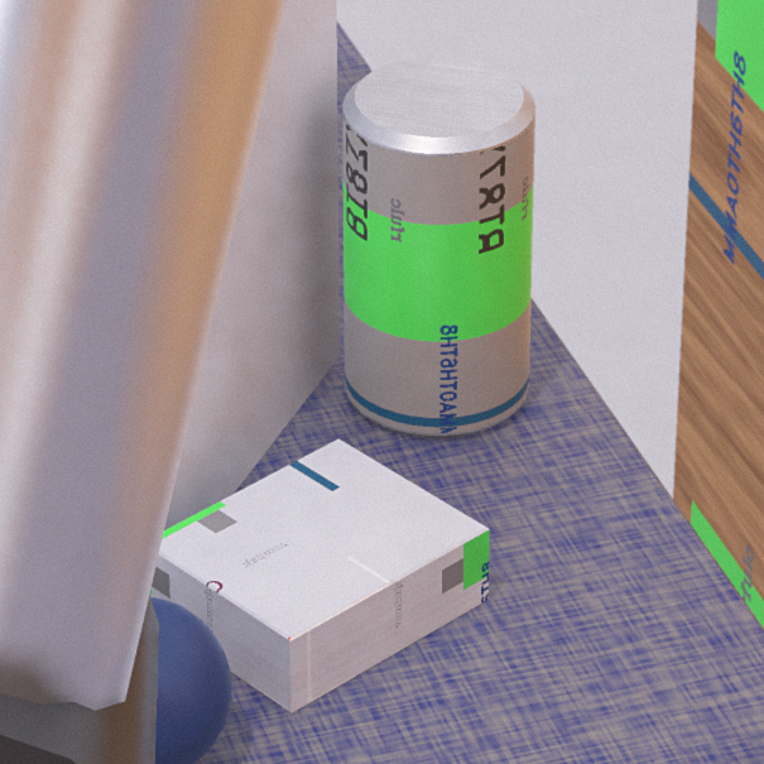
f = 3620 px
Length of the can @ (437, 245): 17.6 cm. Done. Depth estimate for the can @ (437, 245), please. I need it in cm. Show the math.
True size = 17.6 cm (given)
Opposite edges: (438, 57), (438, 437)
Size in pixels = 437 - 57 = 380 px
Depth = focal length * true size / size in pixels = 3620 * 17.6 / 380 = 167.7 cm
